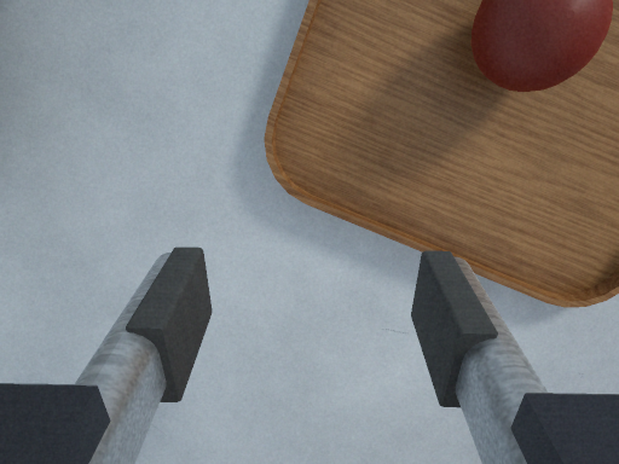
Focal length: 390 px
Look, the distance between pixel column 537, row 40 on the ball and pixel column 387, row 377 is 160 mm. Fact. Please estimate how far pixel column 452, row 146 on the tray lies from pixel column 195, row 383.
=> 177 mm
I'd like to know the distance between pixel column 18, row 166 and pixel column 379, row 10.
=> 173 mm
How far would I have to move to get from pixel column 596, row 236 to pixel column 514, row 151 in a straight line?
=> 53 mm
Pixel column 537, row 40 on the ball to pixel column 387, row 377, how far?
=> 160 mm
